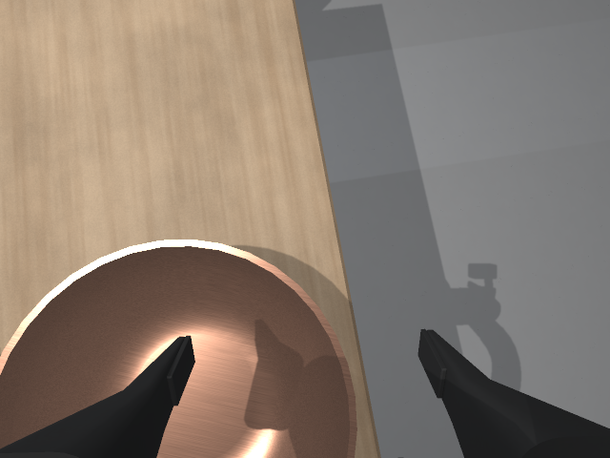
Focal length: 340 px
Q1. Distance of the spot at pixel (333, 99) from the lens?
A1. 121.3 cm

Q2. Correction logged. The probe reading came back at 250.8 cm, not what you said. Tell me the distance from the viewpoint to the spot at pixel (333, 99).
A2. 250.8 cm

